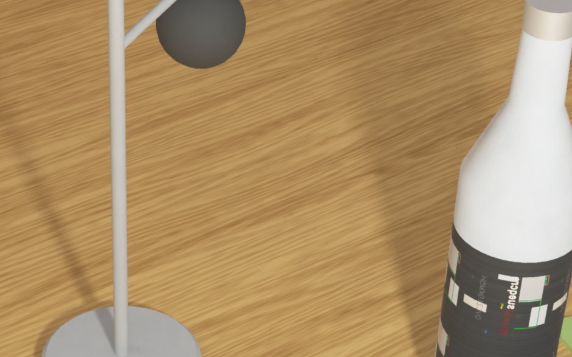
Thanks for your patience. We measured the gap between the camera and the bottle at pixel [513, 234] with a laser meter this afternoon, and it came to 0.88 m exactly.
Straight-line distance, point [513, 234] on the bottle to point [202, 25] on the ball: 0.23 m.
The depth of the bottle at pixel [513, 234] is 0.88 m.
